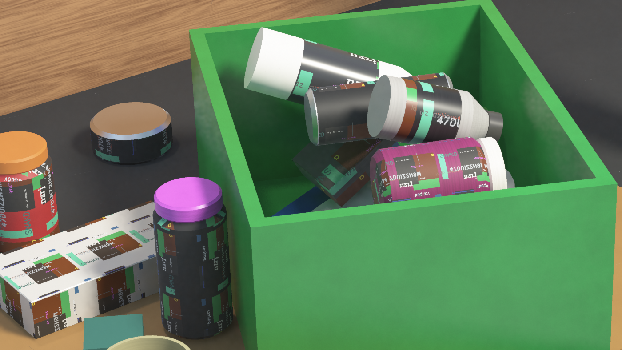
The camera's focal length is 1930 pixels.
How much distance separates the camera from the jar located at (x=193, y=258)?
164 centimetres

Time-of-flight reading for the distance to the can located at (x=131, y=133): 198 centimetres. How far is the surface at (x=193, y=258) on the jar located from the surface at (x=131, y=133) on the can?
36 centimetres

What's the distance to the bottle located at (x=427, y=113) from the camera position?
169 centimetres

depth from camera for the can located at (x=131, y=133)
198 centimetres

